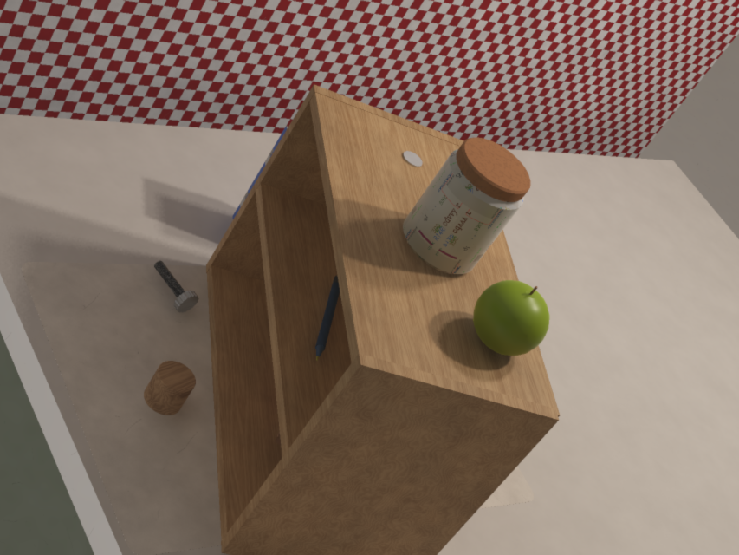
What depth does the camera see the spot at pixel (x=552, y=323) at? approximately 1.88 metres
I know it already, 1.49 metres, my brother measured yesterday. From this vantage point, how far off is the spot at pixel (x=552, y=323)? 1.49 metres
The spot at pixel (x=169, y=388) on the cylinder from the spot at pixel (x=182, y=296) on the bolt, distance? approximately 0.13 metres
